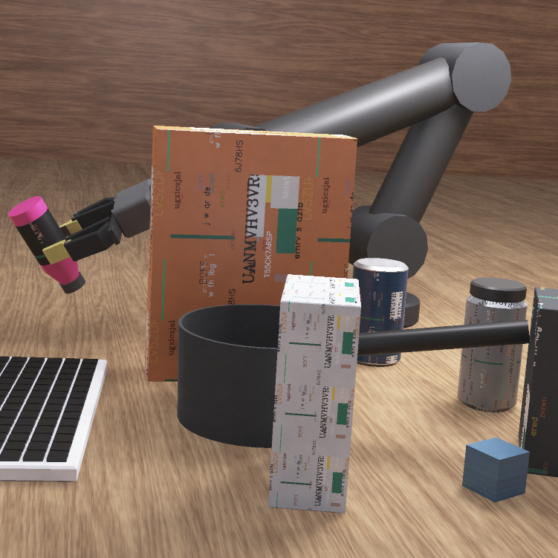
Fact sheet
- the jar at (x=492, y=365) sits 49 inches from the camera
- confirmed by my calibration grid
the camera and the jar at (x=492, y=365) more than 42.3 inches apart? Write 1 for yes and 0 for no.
1

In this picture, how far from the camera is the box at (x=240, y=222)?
~50.6 inches.

